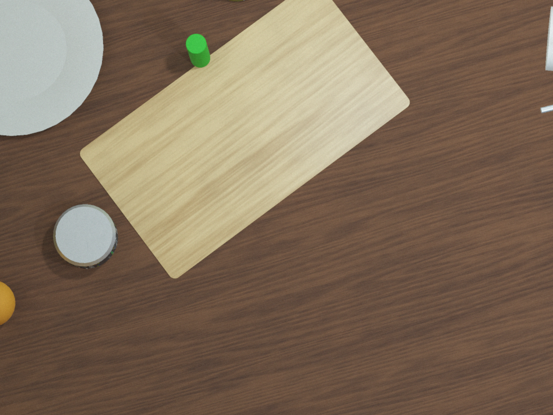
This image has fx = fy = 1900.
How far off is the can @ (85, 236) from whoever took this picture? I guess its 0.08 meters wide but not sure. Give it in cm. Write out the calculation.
Physical size ~ 8.8 cm
Endpoints: (62, 213), (108, 259)
Size in pixels = sqrt((108 - 62)**2 + (259 - 213)**2) = 65 px
Depth = focal length * physical size / size in pixels = 1900 * 8.8 / 65 = 257.2 cm
